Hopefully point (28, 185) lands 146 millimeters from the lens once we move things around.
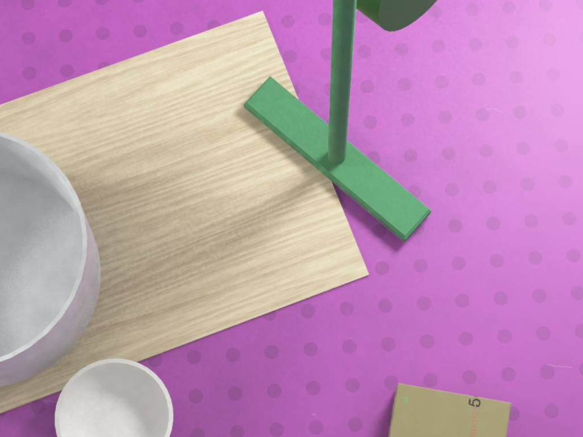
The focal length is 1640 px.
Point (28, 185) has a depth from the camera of 1226 millimeters.
